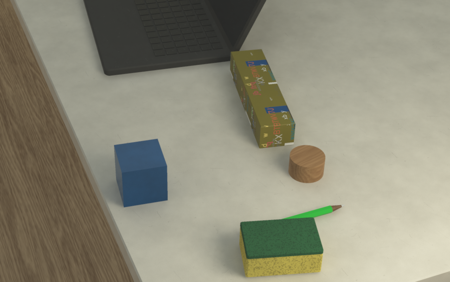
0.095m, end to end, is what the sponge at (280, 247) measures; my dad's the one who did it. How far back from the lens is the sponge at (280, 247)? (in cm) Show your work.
Real size = 9.5 cm (your figure)
Edges: (240, 249), (321, 244)
Apparent size = sqrt((321 - 240)^2 + (249 - 244)^2) = 81 px
Focal length: about 870 px
Distance = focal length * real size / apparent size = 870 * 9.5 / 81 = 102.0 cm
